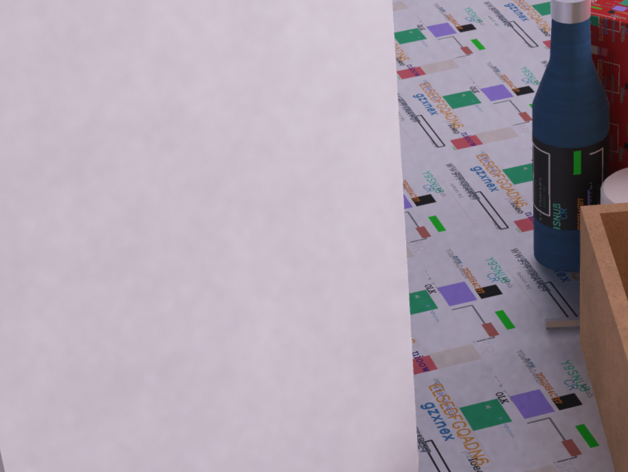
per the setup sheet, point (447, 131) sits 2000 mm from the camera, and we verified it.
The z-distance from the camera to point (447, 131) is 2000 mm.
